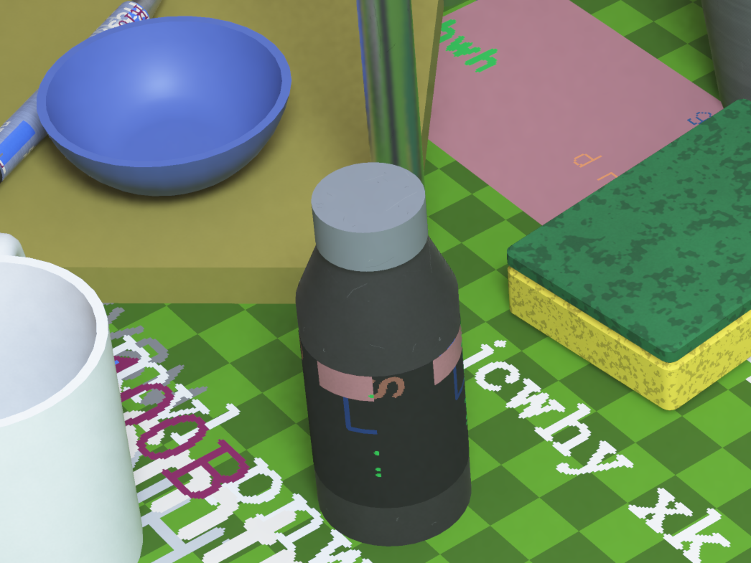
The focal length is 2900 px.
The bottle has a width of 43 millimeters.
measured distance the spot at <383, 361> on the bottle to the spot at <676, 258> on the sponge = 129 millimeters
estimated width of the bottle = 43 millimeters
